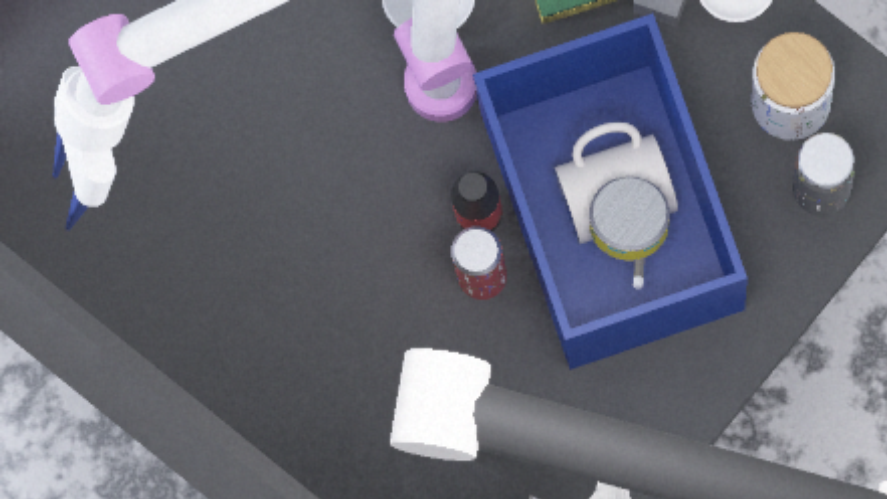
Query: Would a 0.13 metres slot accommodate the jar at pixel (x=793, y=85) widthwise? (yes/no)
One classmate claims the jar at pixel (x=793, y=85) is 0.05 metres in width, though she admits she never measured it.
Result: yes
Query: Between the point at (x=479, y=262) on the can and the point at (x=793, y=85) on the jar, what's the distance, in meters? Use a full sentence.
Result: In the real scene, the point at (x=479, y=262) on the can and the point at (x=793, y=85) on the jar are separated by 0.38 metres, point to point.
